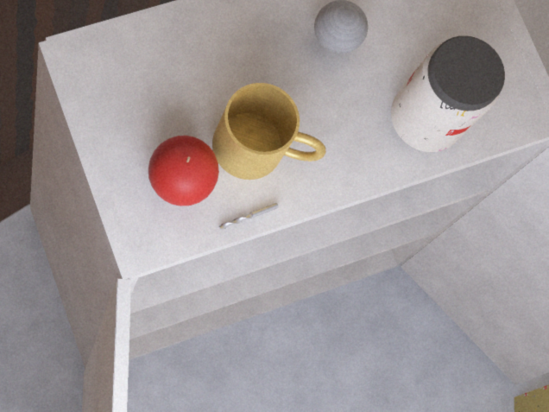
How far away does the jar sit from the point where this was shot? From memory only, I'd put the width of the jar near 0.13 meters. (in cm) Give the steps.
Real size ≈ 7.9 cm
Edges: (420, 66), (476, 122)
Apparent size = √((476 − 420)² + (122 − 66)²) = 79 px
Focal length ≈ 1330 px
Depth = focal length × real size / apparent size = 1330 × 7.9 / 79 = 133.0 cm
